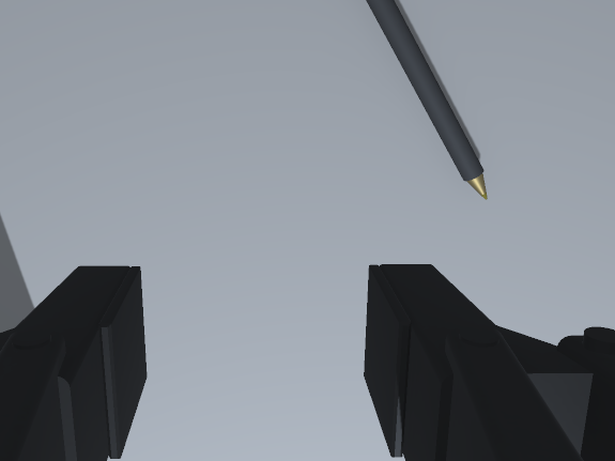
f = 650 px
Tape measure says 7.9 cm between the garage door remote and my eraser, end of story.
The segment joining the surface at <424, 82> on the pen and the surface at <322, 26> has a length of 3.9 cm.
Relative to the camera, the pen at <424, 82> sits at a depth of 21.9 cm.
